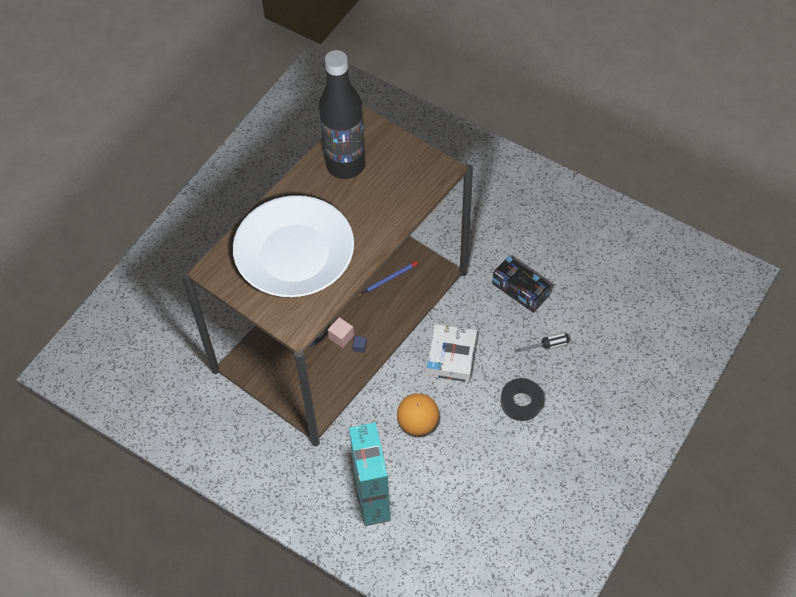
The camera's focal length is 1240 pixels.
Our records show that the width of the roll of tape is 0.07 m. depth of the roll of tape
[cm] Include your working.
Real size = 7.0 cm (as stated)
Opposite edges: (501, 399), (542, 399)
Size in the image = 542 - 501 = 41 px
Distance = focal length · real size / size in the image = 1240 · 7.0 / 41 = 211.7 cm
